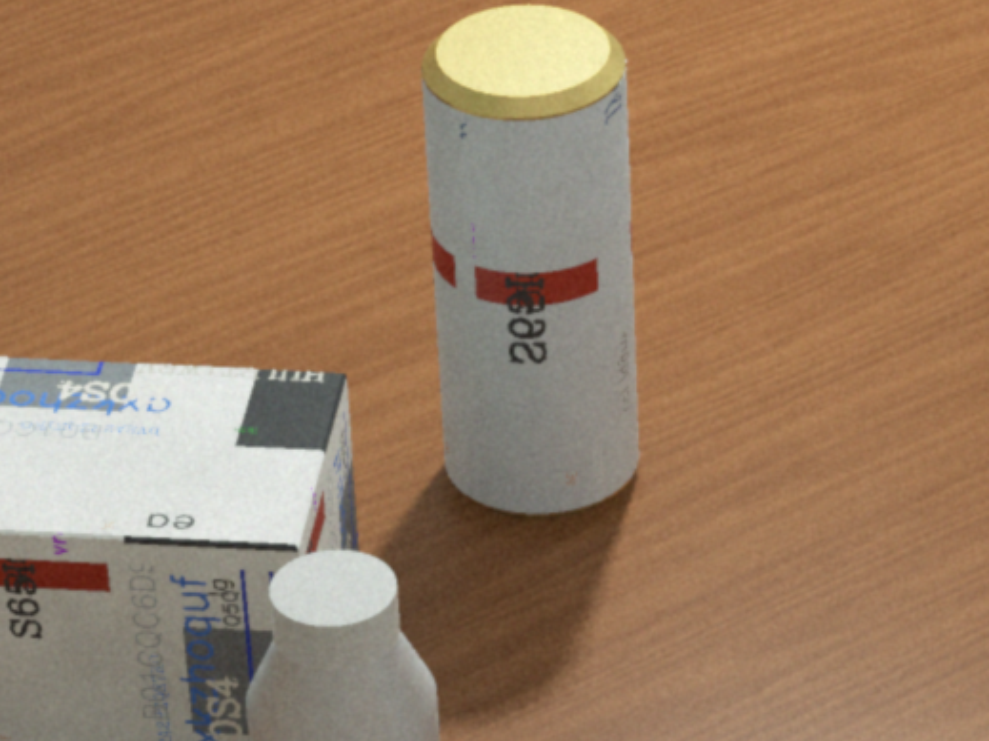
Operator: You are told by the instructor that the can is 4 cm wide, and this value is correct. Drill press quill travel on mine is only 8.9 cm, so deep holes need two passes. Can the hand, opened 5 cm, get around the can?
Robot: Yep.
